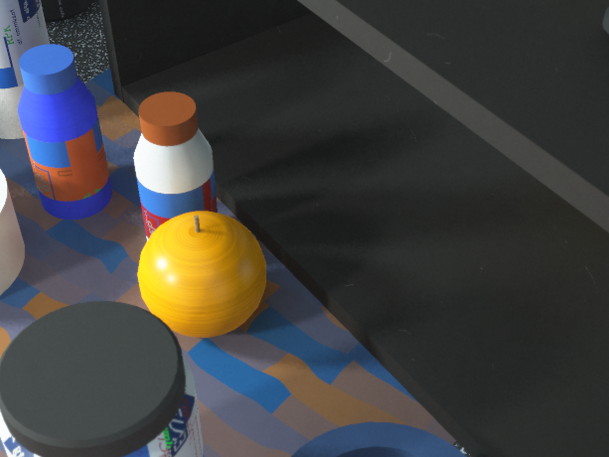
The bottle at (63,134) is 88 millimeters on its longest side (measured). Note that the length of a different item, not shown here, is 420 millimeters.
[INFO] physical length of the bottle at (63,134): 88 millimeters
